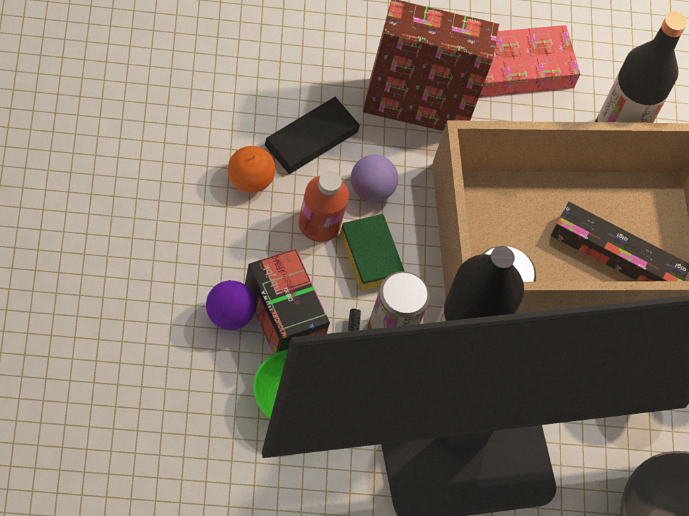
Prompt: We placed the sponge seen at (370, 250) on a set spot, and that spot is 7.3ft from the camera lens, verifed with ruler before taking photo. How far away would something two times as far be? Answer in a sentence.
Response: That comes to 14.6ft.

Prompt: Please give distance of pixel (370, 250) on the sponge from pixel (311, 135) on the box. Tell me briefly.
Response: Straight line: 0.6ft.

